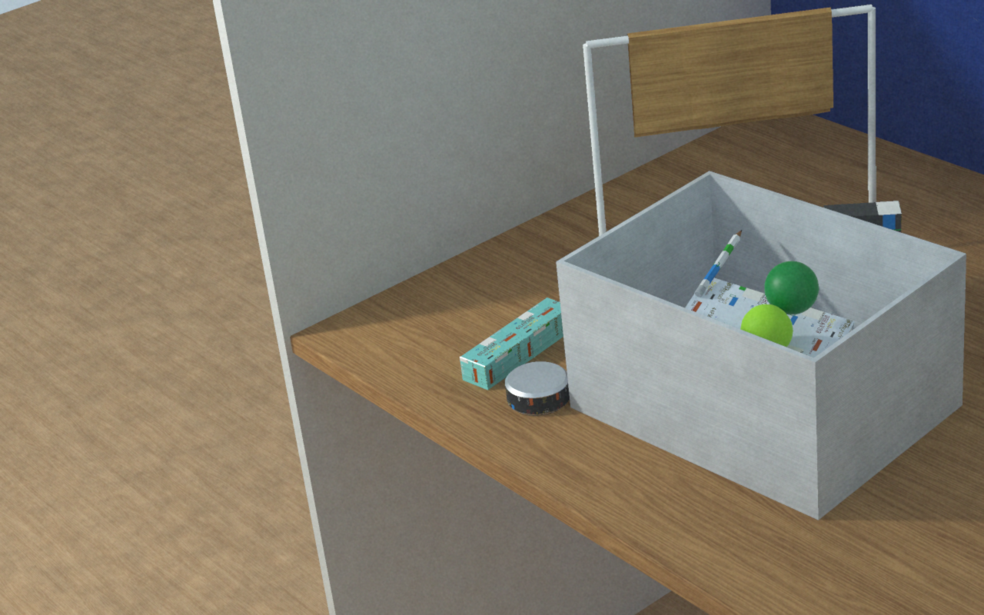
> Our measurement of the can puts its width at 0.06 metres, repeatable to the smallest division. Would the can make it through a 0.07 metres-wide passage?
yes
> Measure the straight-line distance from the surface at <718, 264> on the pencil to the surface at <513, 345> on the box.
0.23 metres
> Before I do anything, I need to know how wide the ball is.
0.05 metres
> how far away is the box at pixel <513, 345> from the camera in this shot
1.88 metres
